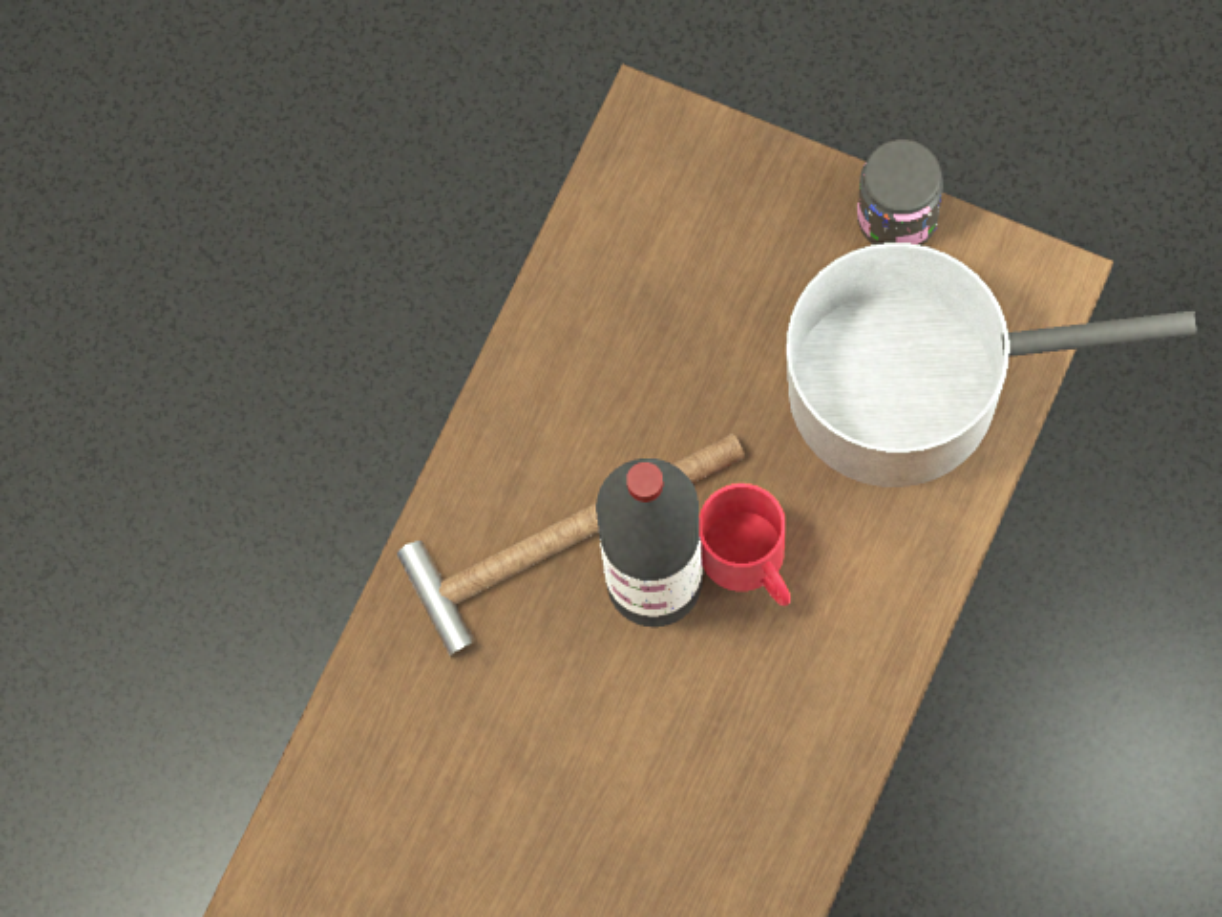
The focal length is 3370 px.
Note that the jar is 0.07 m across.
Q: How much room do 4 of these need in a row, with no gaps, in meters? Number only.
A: 0.28
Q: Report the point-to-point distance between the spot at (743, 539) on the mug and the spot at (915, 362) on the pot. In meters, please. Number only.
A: 0.23
